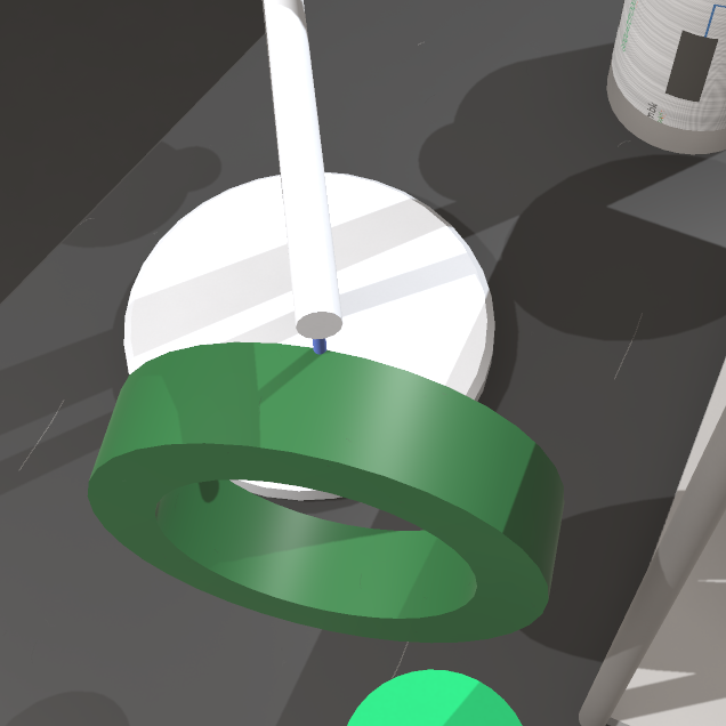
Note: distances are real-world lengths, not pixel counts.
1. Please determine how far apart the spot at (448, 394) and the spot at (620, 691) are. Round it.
16 centimeters.
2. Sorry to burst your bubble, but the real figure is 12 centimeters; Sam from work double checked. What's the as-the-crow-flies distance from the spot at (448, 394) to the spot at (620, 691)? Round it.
12 centimeters.
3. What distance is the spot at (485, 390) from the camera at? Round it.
38 centimeters.
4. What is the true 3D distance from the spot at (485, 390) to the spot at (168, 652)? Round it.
11 centimeters.
